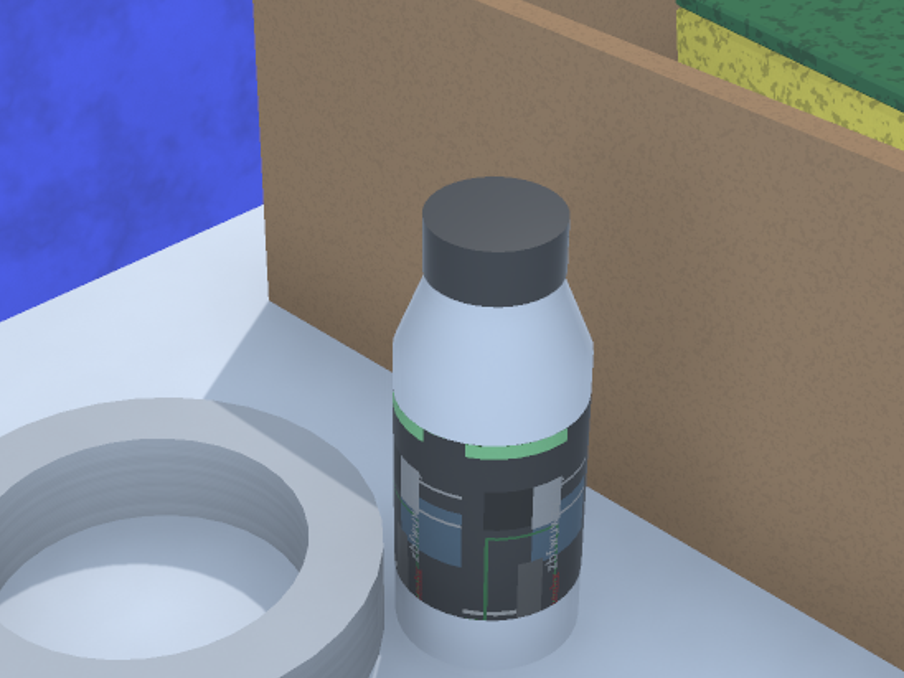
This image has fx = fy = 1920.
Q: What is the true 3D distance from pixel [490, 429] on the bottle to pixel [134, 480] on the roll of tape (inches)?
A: 4.5 inches
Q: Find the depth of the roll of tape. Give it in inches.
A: 18.5 inches
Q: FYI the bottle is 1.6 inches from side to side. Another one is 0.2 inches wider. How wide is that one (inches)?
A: 1.8 inches
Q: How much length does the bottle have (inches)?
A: 4.3 inches
